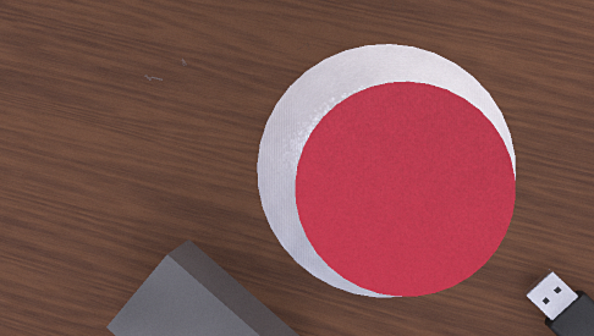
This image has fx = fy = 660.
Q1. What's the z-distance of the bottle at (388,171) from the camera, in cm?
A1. Approx. 9.3 cm.

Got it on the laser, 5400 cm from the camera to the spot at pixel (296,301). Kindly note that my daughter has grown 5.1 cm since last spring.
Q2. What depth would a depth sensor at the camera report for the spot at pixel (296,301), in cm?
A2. 5400 cm can't be right. It looks like about 24.2 cm.

